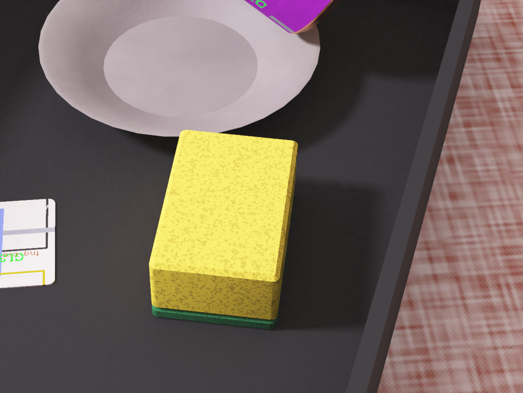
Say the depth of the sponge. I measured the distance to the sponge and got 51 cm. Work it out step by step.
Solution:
Distance = 51.0 cm (as stated)
No estimate is needed, so the answer is 51.0 cm.
